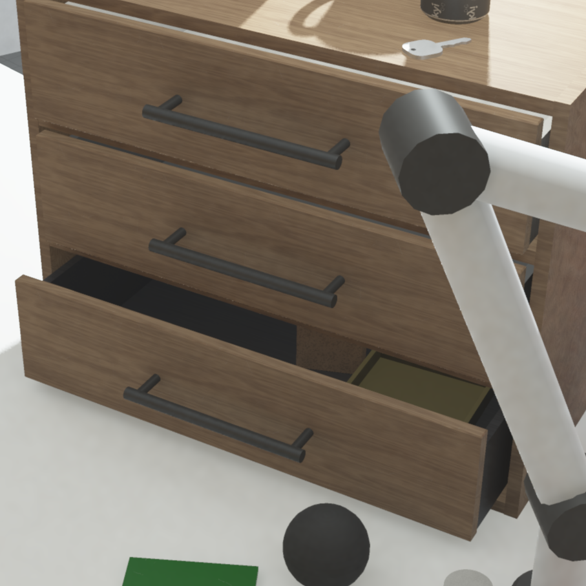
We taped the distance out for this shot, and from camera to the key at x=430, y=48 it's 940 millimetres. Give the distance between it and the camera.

940 millimetres

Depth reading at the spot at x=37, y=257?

1352 millimetres

